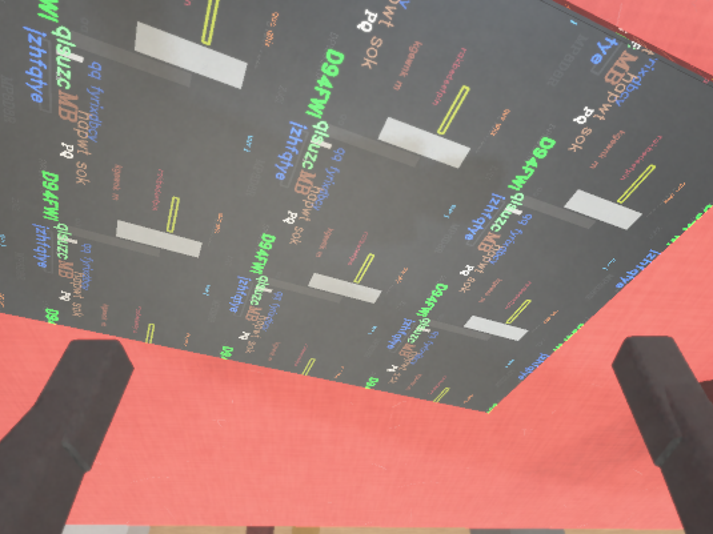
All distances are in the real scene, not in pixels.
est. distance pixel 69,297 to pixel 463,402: 0.174 metres
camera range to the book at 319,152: 0.146 metres
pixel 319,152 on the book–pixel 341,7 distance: 0.04 metres
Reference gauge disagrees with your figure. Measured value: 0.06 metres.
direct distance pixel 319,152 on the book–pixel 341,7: 0.06 metres
